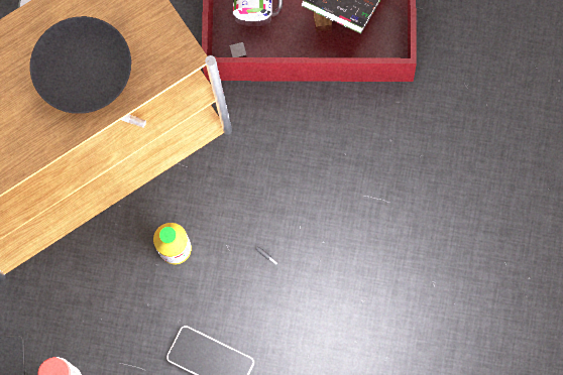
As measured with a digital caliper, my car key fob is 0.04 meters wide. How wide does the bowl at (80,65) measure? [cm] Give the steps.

Distance from the camera ~ 264.9 cm
Edges: (44, 100), (115, 29)
Size in pixels = sqrt((115 - 44)**2 + (100 - 29)**2) = 100 px
Focal length ~ 1630 px
Real size = distance from the camera * size in pixels / focal length = 264.9 * 100 / 1630 = 16.3 cm
